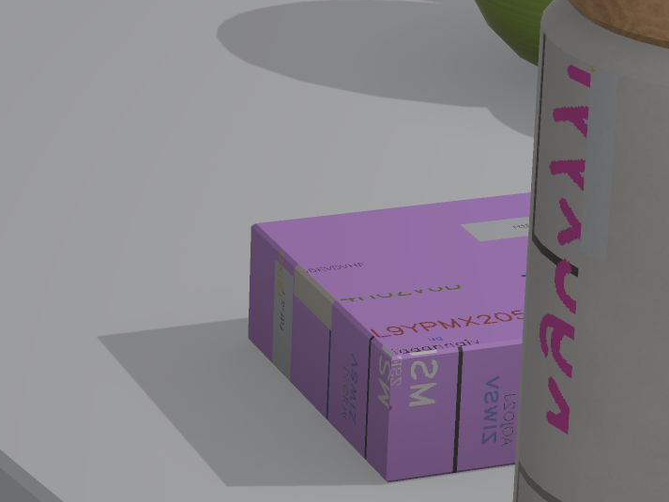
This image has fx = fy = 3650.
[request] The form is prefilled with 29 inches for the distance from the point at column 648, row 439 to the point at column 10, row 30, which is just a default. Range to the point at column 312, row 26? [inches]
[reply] ~40.6 inches.
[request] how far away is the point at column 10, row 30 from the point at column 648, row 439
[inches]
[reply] ~16.1 inches.
